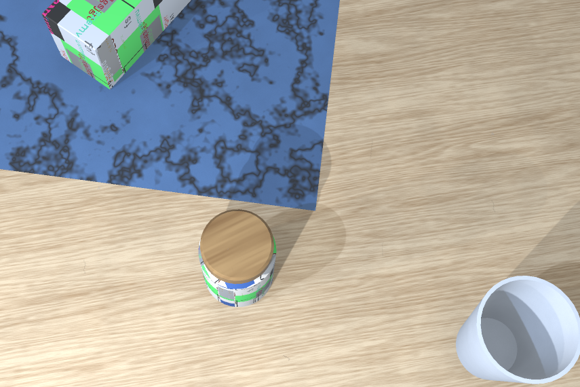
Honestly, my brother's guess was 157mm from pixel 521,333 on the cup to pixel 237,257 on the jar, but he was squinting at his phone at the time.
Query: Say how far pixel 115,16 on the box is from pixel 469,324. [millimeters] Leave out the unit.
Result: 391
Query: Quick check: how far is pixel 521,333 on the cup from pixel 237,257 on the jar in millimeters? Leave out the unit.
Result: 254
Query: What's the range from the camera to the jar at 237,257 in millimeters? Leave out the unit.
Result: 546
